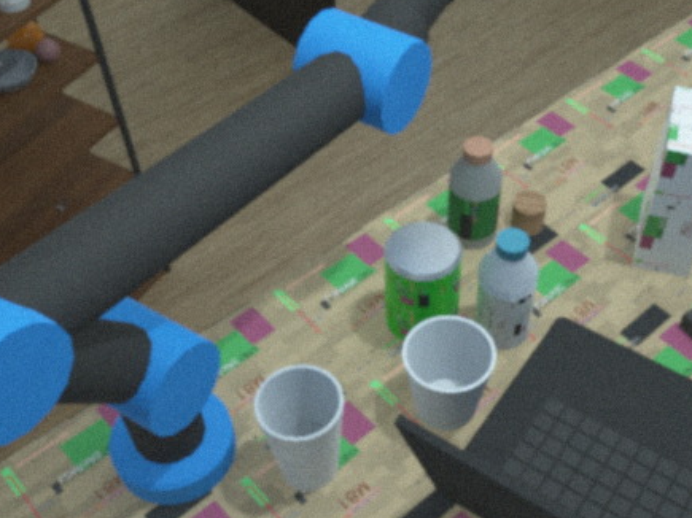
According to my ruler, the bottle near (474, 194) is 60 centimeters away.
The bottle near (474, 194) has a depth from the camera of 60 centimeters.
